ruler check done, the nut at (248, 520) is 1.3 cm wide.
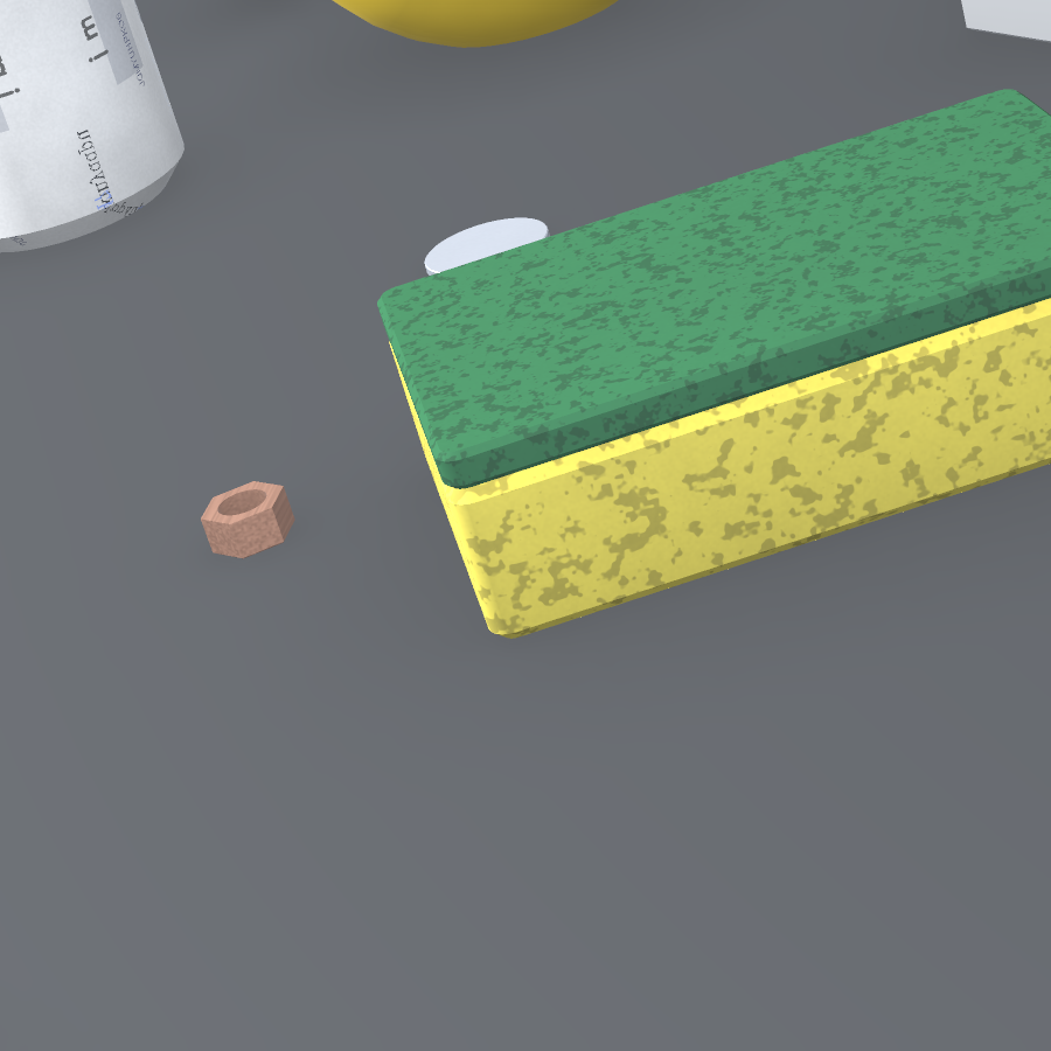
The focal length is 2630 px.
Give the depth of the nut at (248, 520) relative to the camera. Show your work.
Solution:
Physical span ≈ 1.3 cm (your figure)
Endpoints: (206, 536), (289, 504)
Span in pixels = √((289 − 206)² + (536 − 504)²) = 89 px
Distance = focal length × physical span / span in pixels = 2630 × 1.3 / 89 = 38.4 cm
